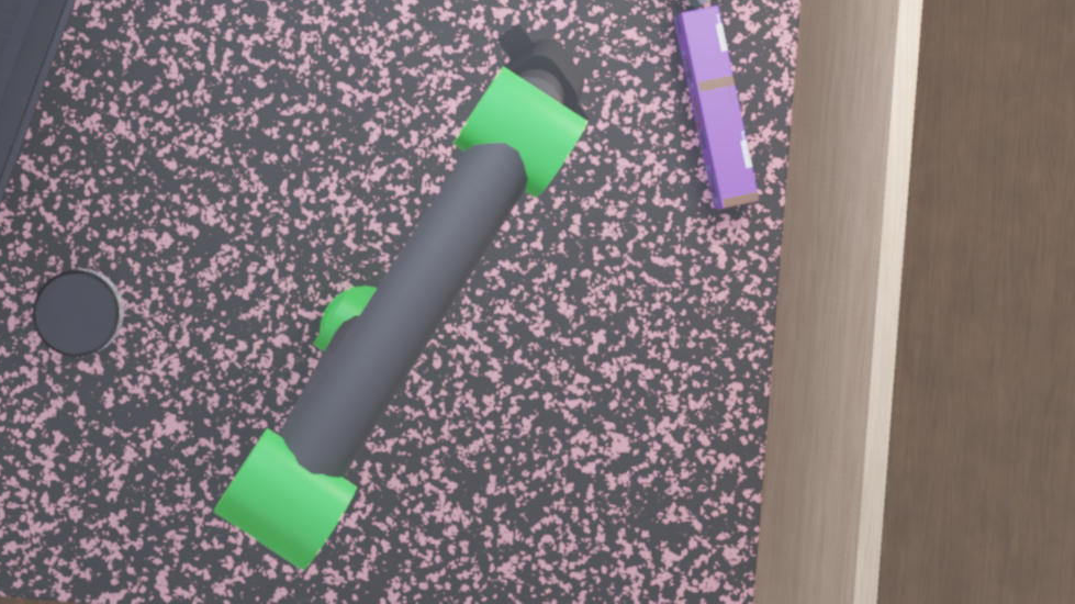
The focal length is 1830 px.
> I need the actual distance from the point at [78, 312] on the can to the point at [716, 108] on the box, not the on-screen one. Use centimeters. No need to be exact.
65 cm.
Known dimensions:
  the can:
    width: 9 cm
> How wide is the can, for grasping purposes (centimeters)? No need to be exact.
9 cm.
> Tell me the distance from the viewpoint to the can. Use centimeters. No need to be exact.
183 cm.
